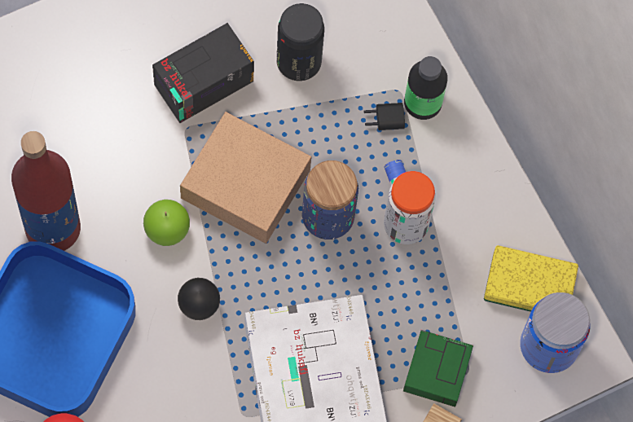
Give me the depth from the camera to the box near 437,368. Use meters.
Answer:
~2.8 m
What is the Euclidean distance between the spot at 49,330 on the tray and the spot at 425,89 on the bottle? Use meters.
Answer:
~0.6 m
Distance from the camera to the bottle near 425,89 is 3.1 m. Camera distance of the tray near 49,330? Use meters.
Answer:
~3 m
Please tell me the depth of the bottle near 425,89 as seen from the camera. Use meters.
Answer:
3.1 m
